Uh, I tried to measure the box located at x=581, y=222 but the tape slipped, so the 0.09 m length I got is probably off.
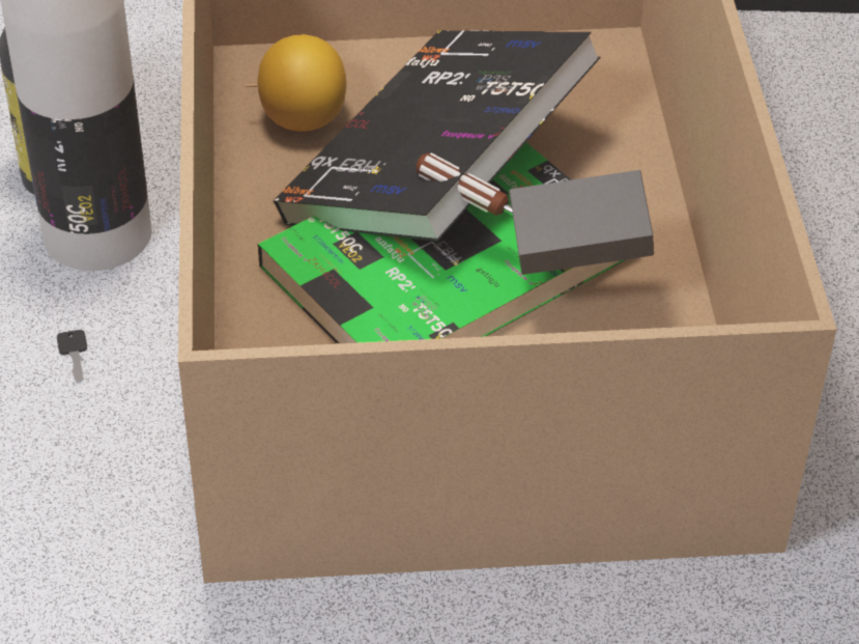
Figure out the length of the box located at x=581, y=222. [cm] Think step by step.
Depth ~ 144.0 cm
Edge pixels: (515, 232), (648, 212)
Span in pixels = sqrt((648 - 515)**2 + (232 - 212)**2) = 134 px
Focal length ~ 1960 px
Physical span = depth * span in pixels / focal length = 144.0 * 134 / 1960 = 9.8 cm
